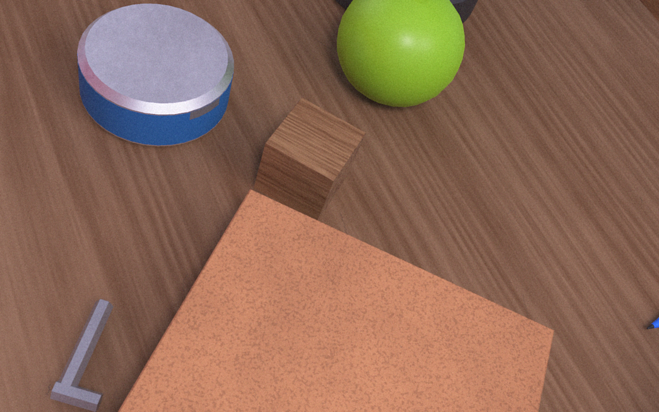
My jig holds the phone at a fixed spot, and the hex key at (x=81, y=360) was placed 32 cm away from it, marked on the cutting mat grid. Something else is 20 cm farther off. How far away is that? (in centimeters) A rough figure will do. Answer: Going by the figure you gave, it's 52 cm.
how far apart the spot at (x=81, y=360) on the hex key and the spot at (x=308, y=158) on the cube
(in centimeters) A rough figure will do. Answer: 15 cm
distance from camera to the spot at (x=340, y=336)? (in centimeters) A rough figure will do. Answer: 32 cm from the camera.
